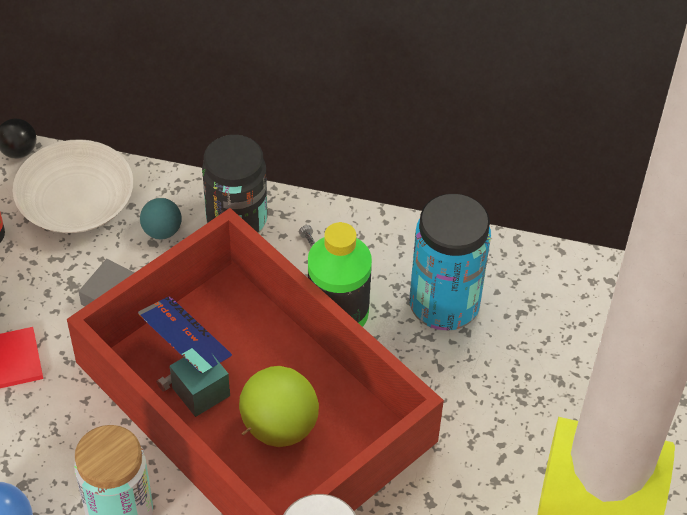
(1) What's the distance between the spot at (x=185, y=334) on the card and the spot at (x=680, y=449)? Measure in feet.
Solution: About 1.6 feet.
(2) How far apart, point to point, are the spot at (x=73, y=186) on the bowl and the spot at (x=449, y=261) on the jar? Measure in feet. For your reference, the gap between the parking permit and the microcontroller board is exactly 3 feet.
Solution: About 1.4 feet.
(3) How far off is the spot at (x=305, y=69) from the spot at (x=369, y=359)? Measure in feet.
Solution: About 1.7 feet.
